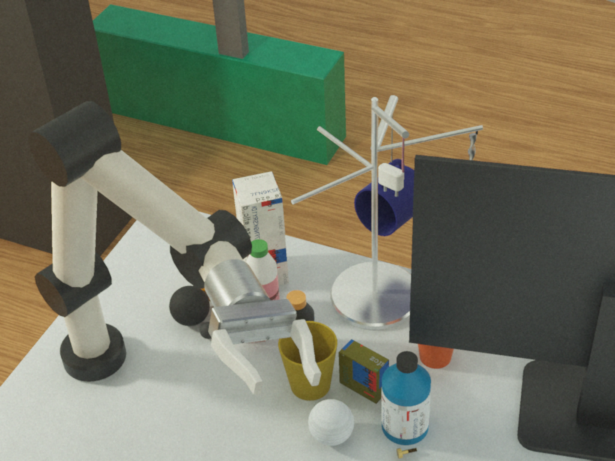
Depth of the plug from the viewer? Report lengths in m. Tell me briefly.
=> 1.42 m or so.
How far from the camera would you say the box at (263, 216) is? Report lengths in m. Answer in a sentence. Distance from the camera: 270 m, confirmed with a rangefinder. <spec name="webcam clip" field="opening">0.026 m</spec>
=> Roughly 1.68 m. The 270 m figure must have the wrong number or unit.
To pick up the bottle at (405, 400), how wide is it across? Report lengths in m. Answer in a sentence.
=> It measures about 0.07 m.
